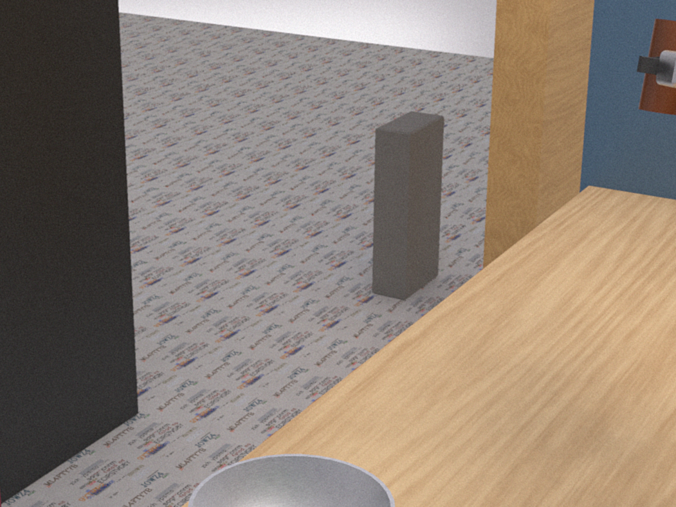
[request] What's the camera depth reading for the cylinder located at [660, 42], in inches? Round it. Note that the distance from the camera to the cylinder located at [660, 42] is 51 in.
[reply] 51 in
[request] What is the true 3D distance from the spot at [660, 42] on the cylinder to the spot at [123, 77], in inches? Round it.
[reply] 200 in
